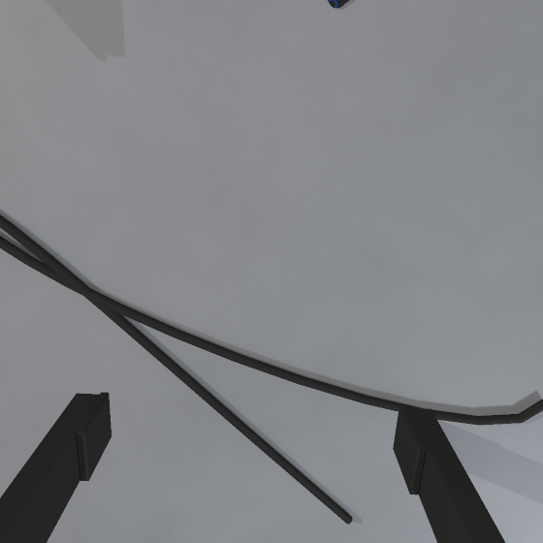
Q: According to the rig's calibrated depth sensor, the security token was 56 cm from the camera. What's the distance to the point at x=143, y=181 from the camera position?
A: Estimated at 18.3 cm.
